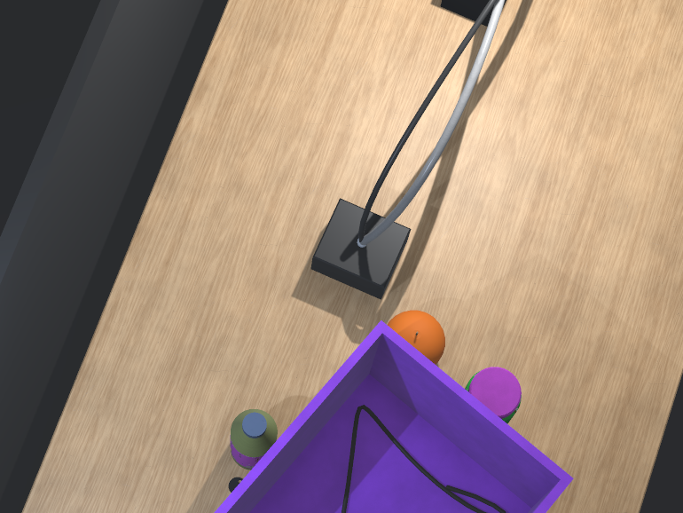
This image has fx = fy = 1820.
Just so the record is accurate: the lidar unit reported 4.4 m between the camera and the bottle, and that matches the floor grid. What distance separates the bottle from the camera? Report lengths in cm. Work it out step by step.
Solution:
Distance from the camera ≈ 440.0 cm (from the question)
No estimate is needed, so the answer is 440.0 cm.
